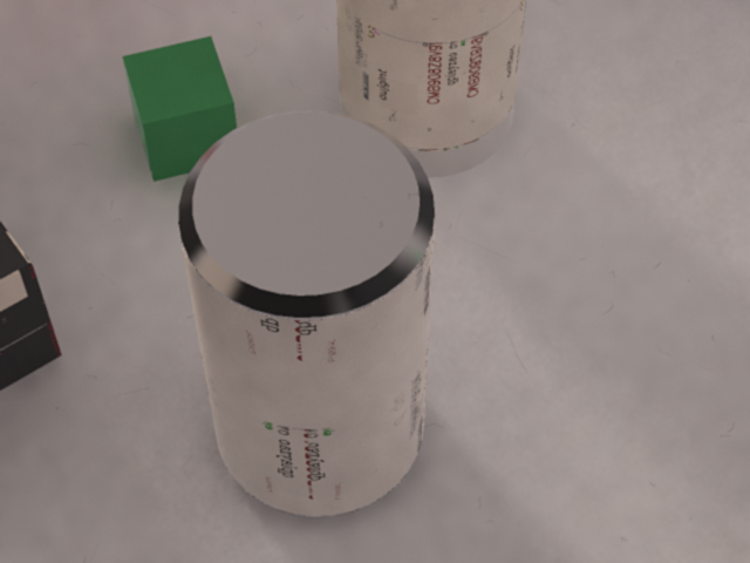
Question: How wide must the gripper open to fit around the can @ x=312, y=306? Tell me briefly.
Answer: About 2.5 in.

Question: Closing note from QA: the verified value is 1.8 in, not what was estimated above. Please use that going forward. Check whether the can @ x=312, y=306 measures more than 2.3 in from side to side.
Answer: Nope

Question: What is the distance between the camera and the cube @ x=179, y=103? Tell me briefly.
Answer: The depth is 15.4 in.

